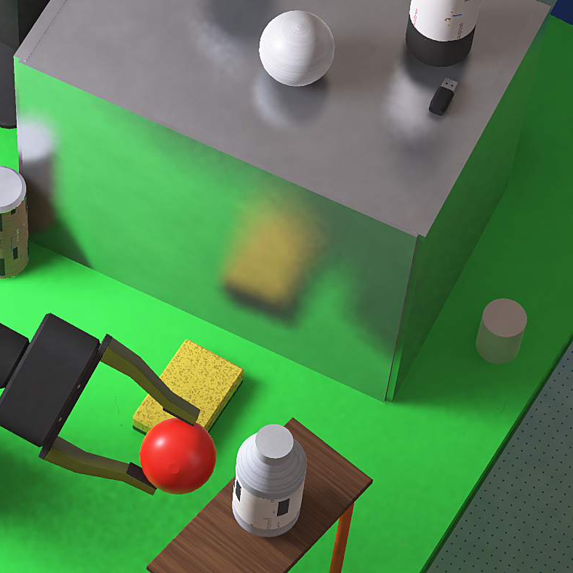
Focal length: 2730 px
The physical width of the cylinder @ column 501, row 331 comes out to 0.04 meters.
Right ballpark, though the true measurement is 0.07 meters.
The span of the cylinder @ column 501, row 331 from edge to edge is 0.07 meters.
